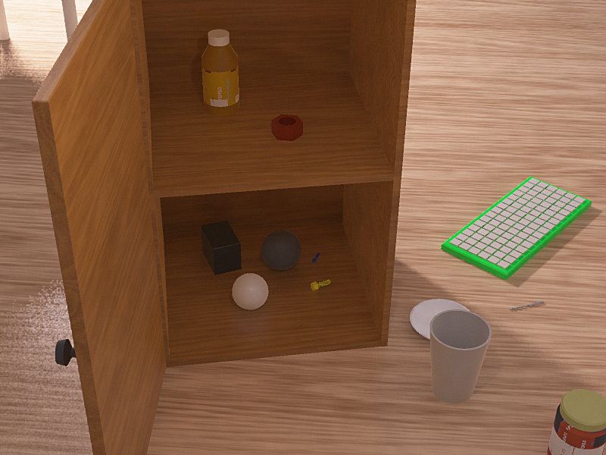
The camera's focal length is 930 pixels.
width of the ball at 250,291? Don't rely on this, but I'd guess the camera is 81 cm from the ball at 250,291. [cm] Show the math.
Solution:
Depth: about 142.7 cm
Endpoints: (232, 291), (267, 291)
Apparent span = 267 - 232 = 35 px
Physical span = depth * apparent span / focal length = 142.7 * 35 / 930 = 5.4 cm
